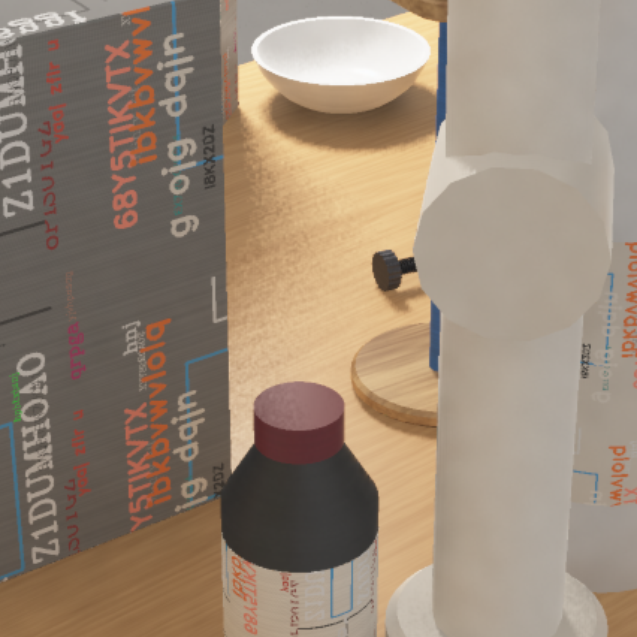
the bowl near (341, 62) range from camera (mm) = 1208
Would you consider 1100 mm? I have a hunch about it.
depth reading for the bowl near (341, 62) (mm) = 1208
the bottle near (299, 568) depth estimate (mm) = 678
